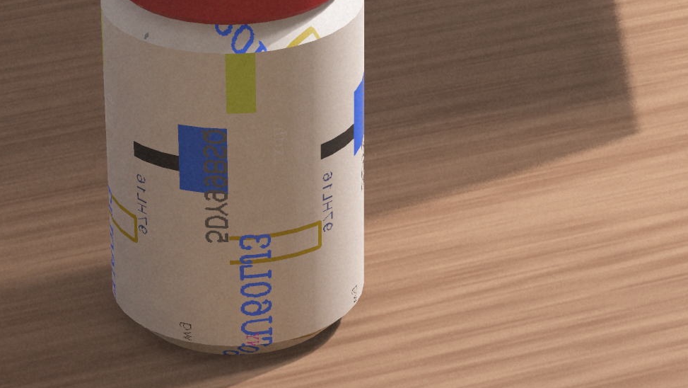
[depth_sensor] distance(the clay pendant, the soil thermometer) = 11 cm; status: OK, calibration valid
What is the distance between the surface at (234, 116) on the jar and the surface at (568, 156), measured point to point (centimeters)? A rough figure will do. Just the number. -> 15
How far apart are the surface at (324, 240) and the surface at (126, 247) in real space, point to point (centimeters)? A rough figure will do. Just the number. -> 5
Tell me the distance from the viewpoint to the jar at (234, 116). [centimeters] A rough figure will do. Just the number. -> 69
